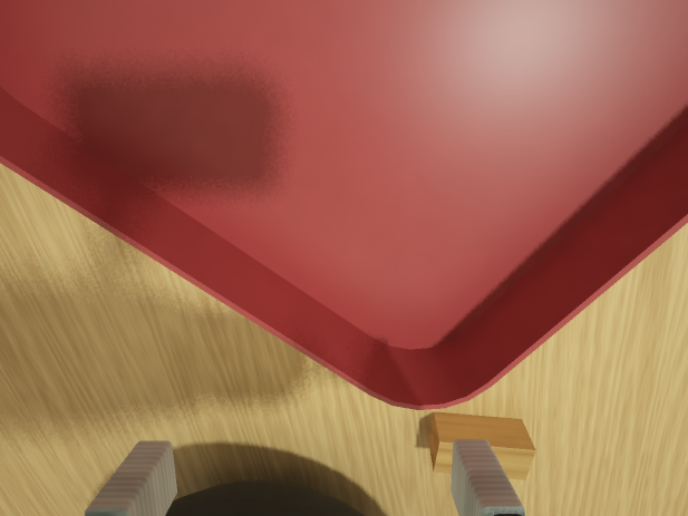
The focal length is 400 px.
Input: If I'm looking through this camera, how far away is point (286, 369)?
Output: 200 millimetres.
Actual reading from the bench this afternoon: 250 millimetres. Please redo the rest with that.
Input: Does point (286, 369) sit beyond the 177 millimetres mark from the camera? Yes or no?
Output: Yes.
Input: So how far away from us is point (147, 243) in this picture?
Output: 171 millimetres.
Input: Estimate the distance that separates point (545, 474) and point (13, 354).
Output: 362 millimetres.
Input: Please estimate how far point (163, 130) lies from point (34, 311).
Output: 148 millimetres.
